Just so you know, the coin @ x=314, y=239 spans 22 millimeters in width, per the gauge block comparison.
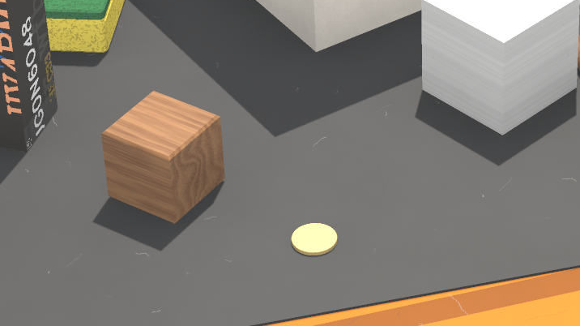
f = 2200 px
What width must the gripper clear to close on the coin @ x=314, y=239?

22 millimeters

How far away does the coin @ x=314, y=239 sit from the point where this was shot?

1088 millimeters

